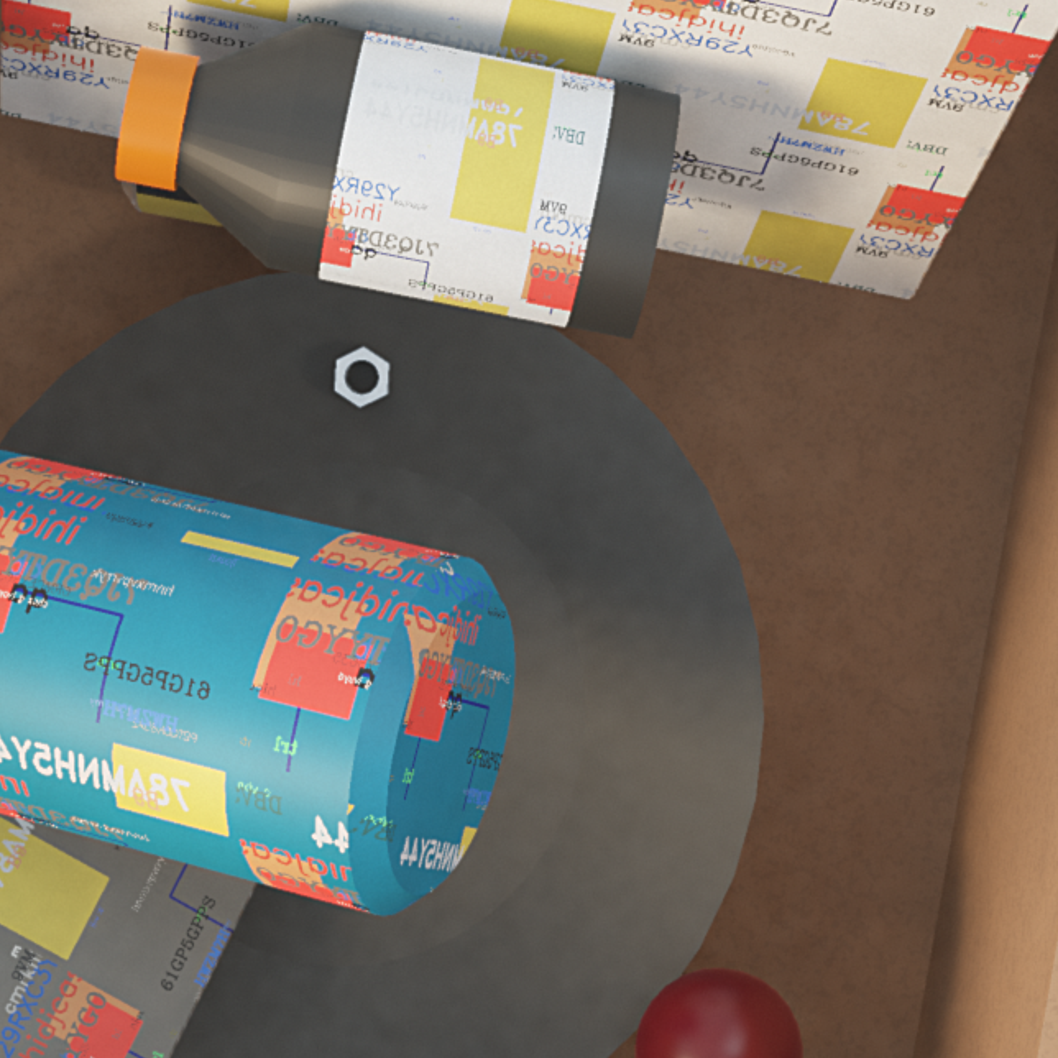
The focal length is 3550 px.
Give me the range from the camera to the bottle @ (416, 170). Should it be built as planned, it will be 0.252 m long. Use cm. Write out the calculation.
True size ≈ 11.9 cm
Endpoints: (124, 110), (660, 218)
Apparent size = sqrt((660 - 124)^2 + (218 - 110)^2) = 547 px
Distance from the camera = focal length * true size / apparent size = 3550 * 11.9 / 547 = 77.2 cm
